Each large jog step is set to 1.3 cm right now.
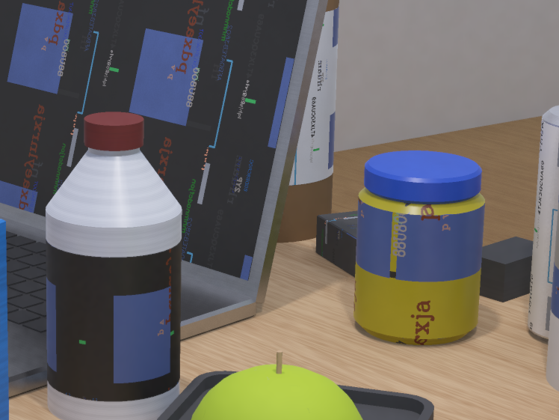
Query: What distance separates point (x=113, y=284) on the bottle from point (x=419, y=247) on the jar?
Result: ~20.9 cm.
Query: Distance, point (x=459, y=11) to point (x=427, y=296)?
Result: ~324.3 cm.
